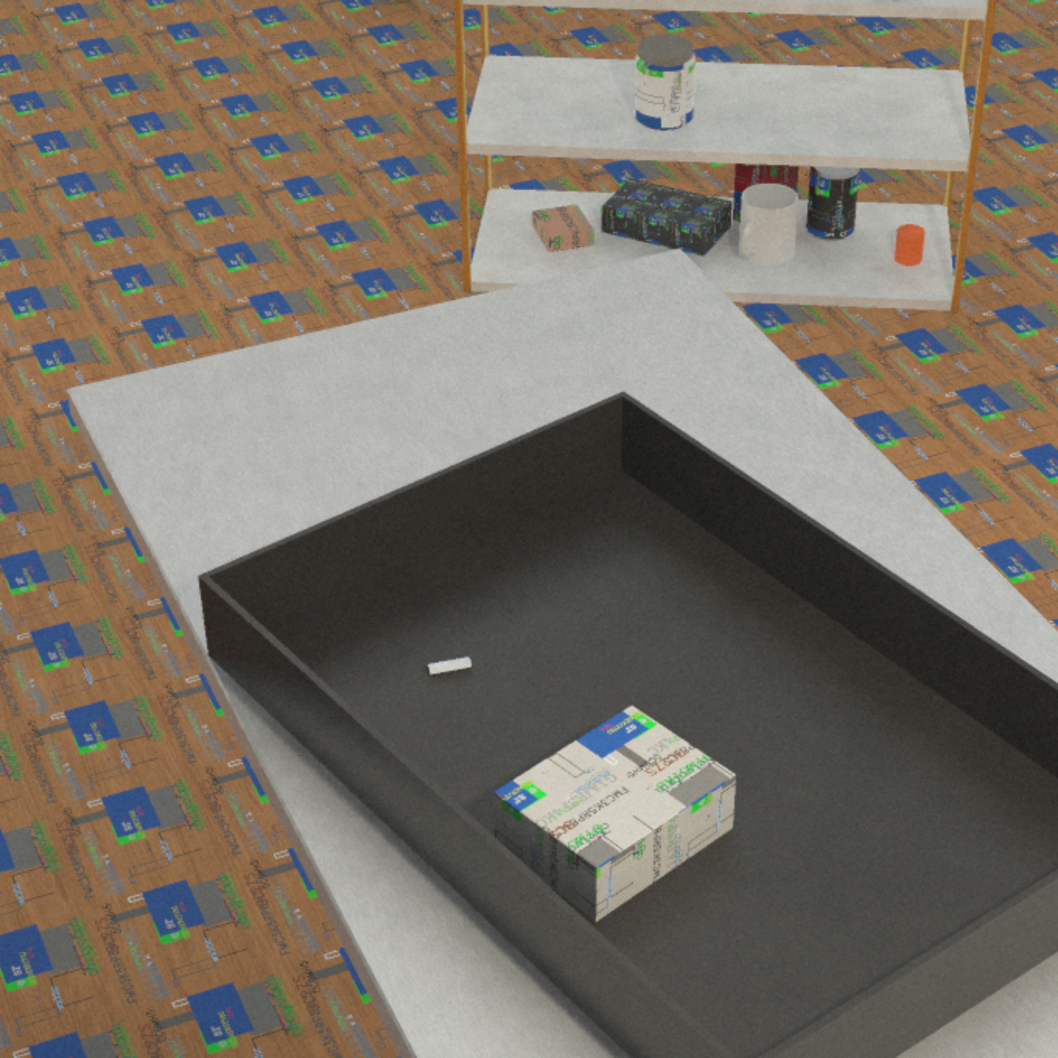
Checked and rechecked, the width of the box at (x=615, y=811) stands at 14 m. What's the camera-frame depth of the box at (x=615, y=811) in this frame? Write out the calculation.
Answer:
14 m can't be right, so I'll go by the picture.
True size ≈ 14.1 cm
Opposite edges: (528, 868), (699, 750)
Size in pixels = √((699 - 528)² + (868 - 750)²) = 208 px
Focal length ≈ 2310 px
Distance from the camera = focal length × true size / size in pixels = 2310 × 14.1 / 208 = 156.6 cm
